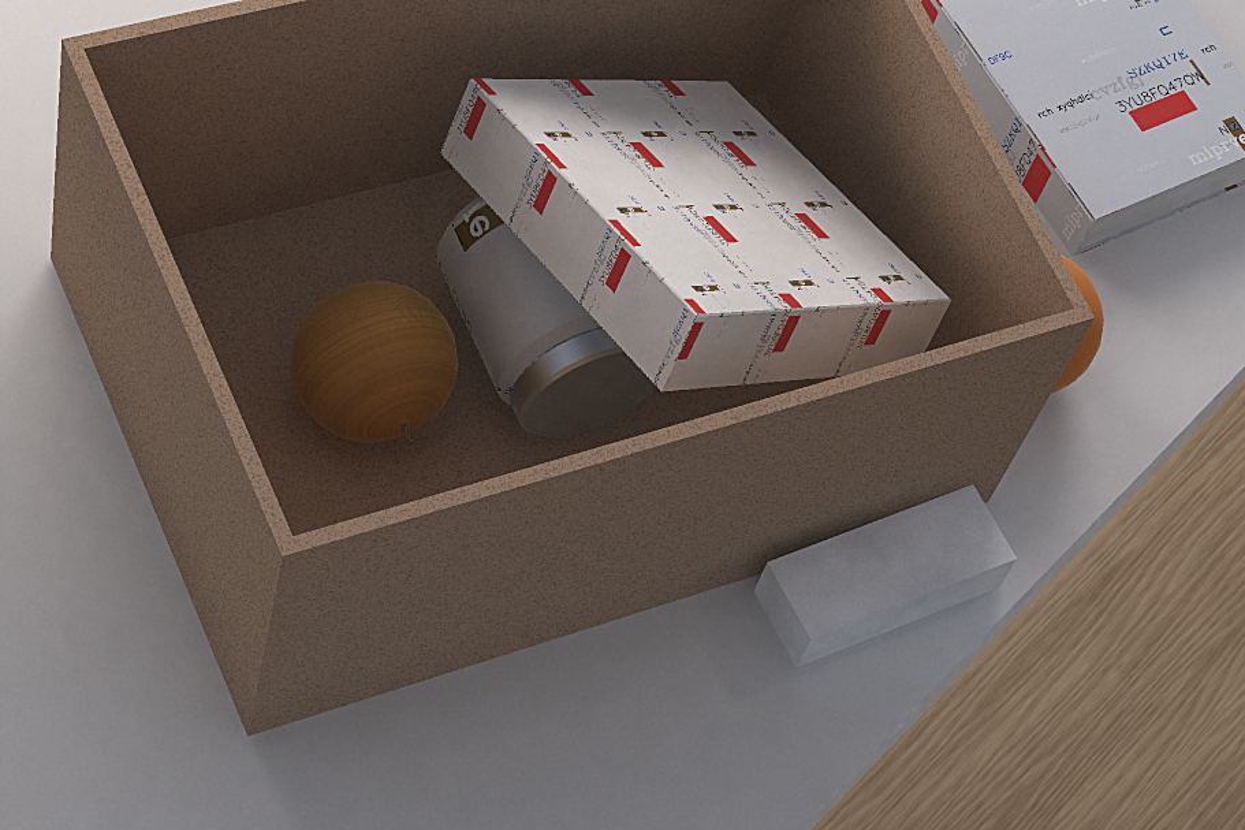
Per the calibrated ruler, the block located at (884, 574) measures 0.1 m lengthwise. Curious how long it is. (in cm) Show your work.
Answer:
Actual size = 10.0 cm, as given
Answer: 10.0 cm
